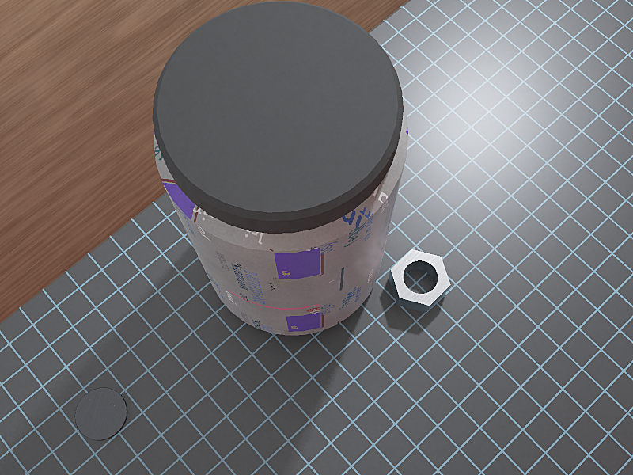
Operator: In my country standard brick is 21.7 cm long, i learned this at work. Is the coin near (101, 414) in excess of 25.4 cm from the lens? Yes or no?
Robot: Yes.
